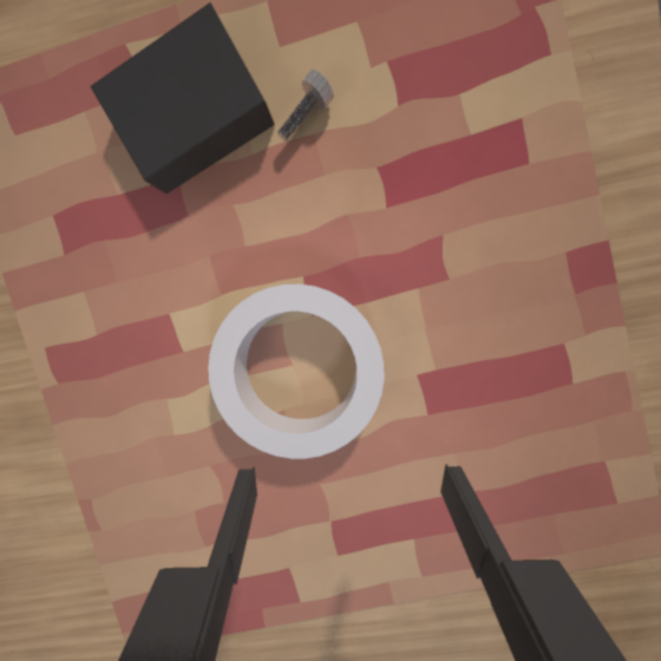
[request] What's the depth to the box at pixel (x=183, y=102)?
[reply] 7 in
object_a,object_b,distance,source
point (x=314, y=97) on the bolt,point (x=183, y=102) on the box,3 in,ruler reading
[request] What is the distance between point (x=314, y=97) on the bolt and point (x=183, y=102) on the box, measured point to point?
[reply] 3 in
